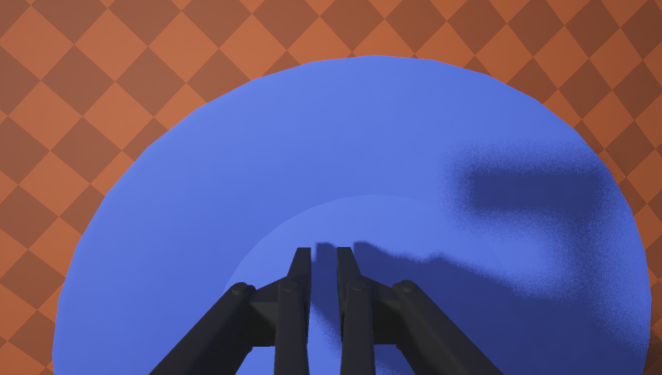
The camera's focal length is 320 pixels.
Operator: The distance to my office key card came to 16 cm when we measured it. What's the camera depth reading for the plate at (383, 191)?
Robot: The depth of the plate at (383, 191) is 13.8 cm.
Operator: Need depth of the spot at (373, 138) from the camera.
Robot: Measured from the camera, the spot at (373, 138) is 12.7 cm away.
